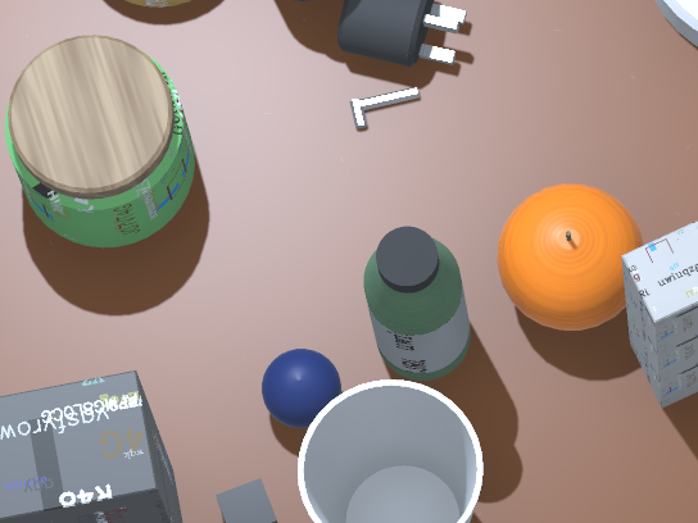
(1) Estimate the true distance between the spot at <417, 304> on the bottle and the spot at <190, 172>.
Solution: It comes to 0.18m.
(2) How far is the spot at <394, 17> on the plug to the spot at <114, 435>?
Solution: ~0.33m
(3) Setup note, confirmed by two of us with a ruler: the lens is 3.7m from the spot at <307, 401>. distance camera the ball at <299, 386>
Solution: 3.7m.
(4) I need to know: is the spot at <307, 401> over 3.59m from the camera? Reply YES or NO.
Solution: YES
